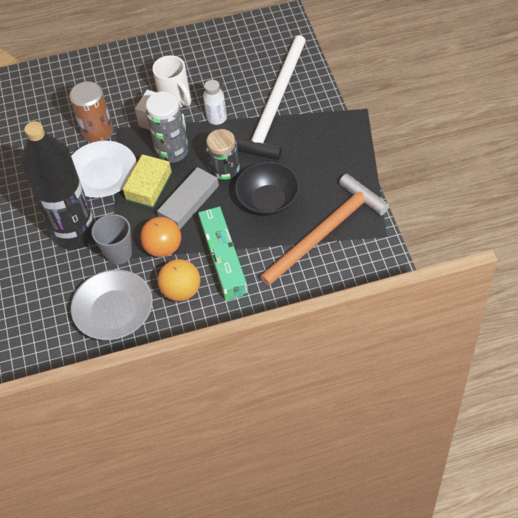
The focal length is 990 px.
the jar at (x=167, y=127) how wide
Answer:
In reality, the jar at (x=167, y=127) is 0.07 m wide.
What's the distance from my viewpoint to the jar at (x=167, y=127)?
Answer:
In camera coordinates, the jar at (x=167, y=127) has a depth of 1.94 m.
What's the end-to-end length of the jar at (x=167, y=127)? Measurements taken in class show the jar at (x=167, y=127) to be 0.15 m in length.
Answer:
The longest visible dimension of the jar at (x=167, y=127) is 0.15 m.
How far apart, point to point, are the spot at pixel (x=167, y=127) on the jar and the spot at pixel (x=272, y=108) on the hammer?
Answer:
The spot at pixel (x=167, y=127) on the jar and the spot at pixel (x=272, y=108) on the hammer are 0.25 m apart.
